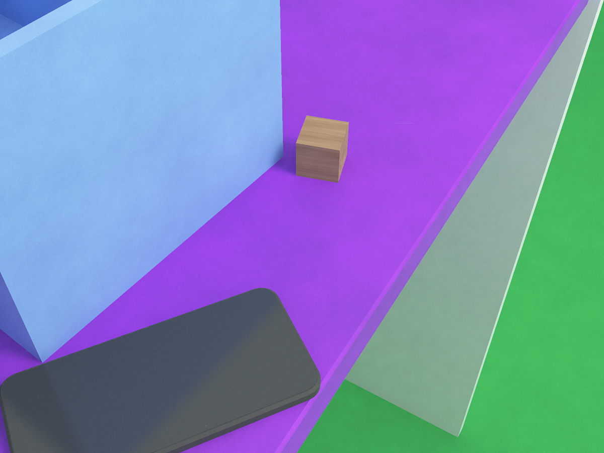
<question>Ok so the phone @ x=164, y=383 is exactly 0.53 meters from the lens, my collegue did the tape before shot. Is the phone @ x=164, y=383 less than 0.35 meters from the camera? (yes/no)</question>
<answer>No</answer>
